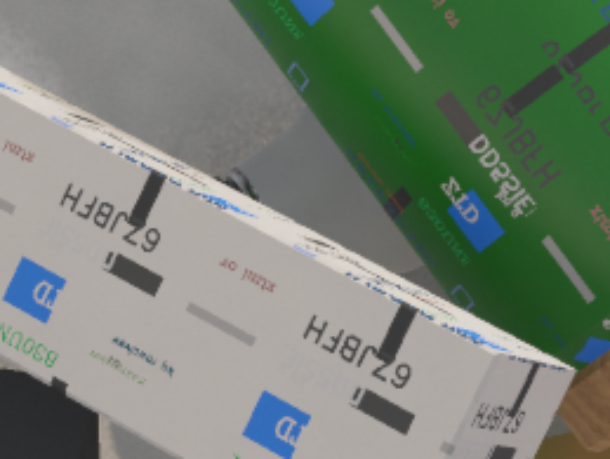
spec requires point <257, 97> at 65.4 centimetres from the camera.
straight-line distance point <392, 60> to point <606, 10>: 4 centimetres
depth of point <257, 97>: 76.2 centimetres
